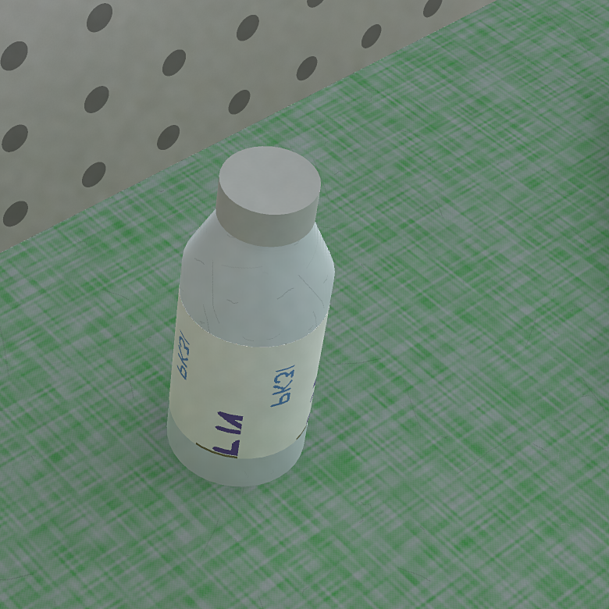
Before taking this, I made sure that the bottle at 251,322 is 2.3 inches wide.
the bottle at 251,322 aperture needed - 2.3 inches.
